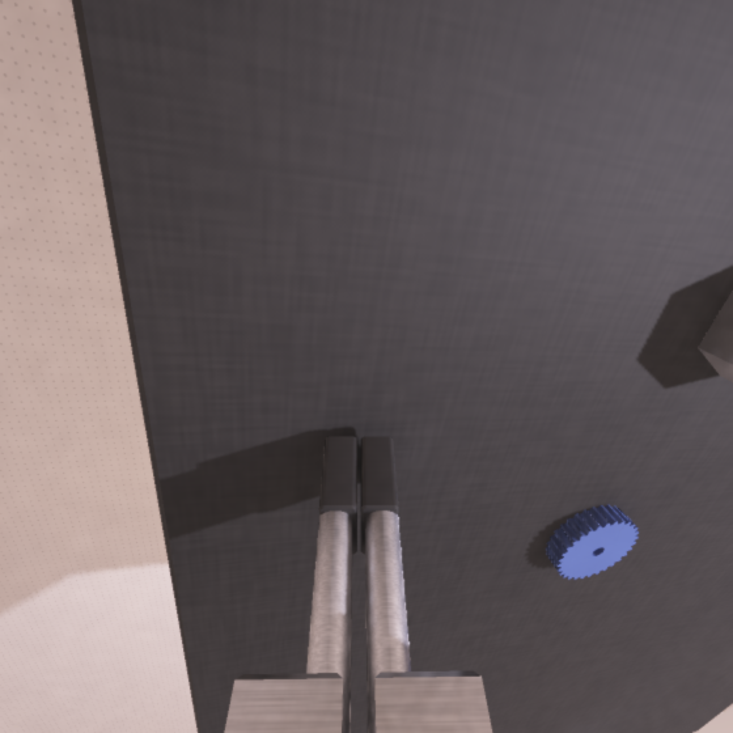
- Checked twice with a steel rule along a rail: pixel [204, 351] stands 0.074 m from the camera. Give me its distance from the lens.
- 0.074 m
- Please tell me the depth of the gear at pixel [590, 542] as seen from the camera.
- Approx. 0.13 m
